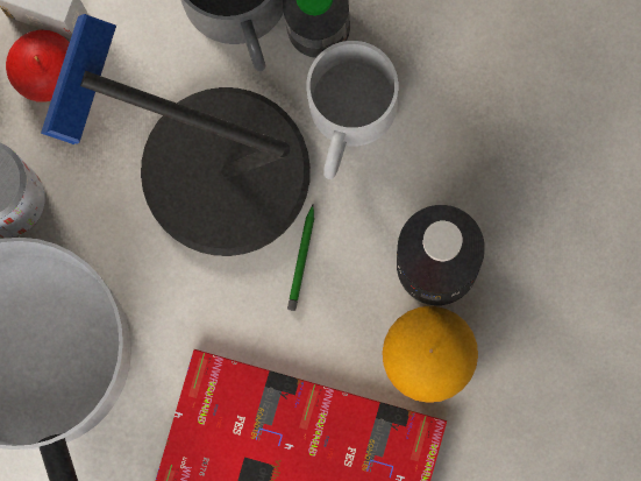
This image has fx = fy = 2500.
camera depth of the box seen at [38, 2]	2.1 m
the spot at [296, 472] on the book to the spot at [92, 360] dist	0.2 m
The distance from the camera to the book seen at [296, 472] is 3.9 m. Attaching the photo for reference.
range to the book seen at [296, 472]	3.9 m
